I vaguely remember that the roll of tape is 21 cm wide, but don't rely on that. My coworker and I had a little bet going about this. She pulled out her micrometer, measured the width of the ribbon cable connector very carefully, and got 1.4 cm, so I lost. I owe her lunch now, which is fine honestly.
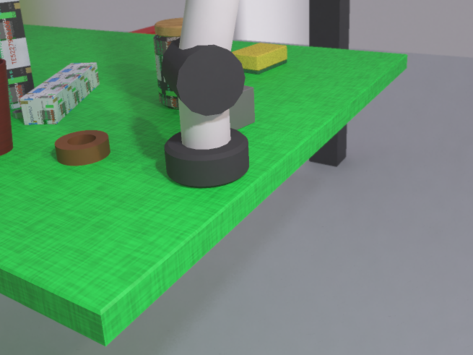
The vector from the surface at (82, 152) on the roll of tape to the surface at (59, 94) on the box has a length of 18 cm.
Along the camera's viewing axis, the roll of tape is 57 cm out.
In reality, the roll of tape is 6 cm wide.
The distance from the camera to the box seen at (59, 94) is 71 cm.
